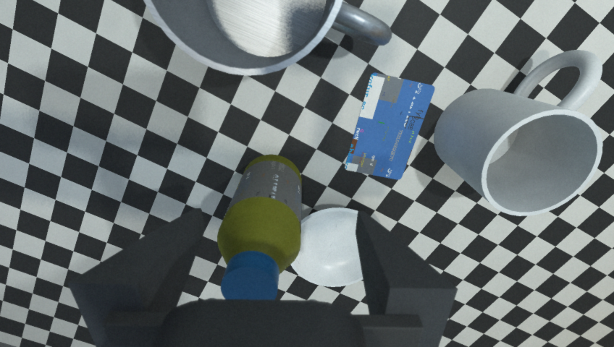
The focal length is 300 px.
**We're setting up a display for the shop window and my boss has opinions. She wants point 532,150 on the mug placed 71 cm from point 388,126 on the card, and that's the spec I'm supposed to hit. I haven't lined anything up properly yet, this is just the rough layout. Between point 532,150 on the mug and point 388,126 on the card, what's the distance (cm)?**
11.3 cm

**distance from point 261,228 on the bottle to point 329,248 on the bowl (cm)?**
14.5 cm

